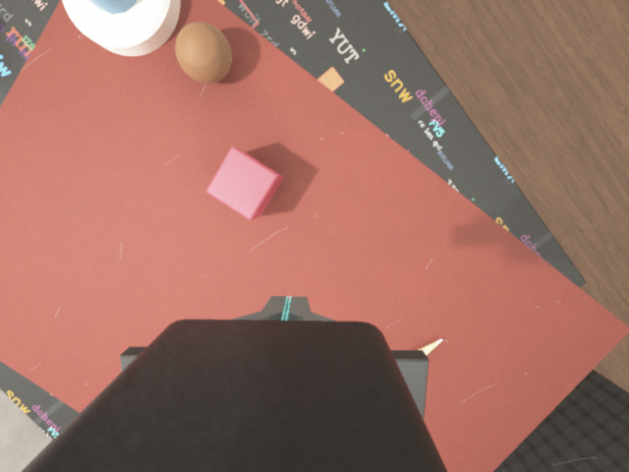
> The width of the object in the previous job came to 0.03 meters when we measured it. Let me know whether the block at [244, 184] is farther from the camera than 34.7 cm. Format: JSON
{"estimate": false}
